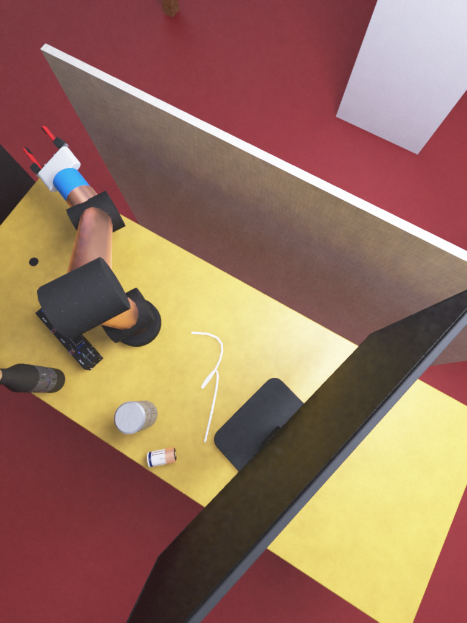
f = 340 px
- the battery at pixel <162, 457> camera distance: 77 centimeters
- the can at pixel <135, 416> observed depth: 71 centimeters
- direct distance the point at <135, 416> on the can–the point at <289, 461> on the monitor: 38 centimeters
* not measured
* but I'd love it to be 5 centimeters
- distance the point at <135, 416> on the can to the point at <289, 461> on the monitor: 38 centimeters
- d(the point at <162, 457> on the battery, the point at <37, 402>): 100 centimeters
